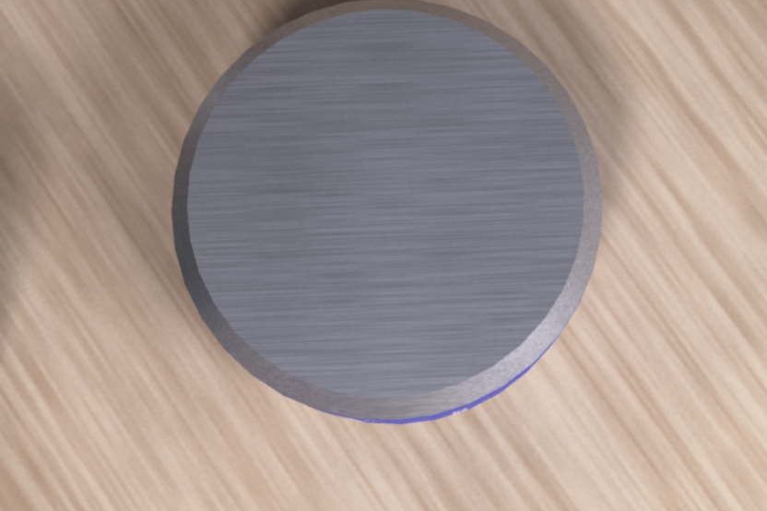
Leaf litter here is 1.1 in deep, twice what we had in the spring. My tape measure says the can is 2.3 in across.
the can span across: 2.3 in
